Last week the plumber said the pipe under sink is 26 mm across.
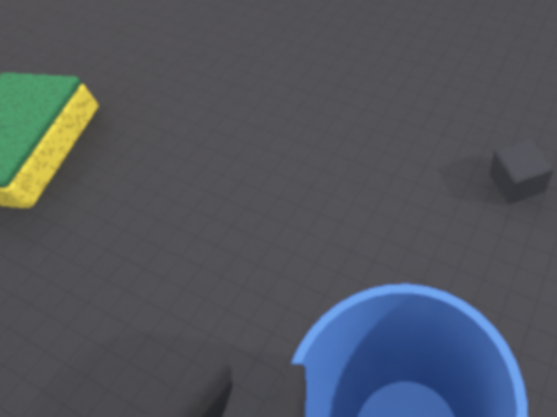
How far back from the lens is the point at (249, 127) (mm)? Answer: 332 mm
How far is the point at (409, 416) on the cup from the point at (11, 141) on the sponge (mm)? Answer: 278 mm
